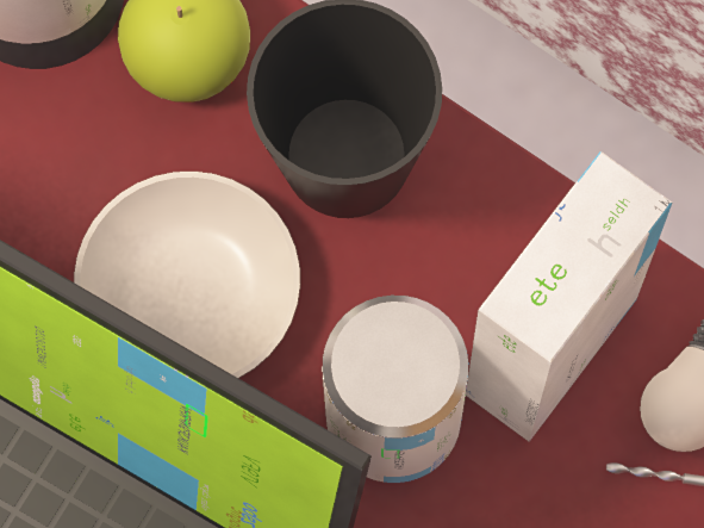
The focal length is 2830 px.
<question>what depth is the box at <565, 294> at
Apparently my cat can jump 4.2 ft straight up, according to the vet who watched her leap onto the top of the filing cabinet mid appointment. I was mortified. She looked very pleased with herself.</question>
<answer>Its depth is about 4 ft.</answer>
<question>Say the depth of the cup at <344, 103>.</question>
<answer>I'd estimate 4.7 ft.</answer>
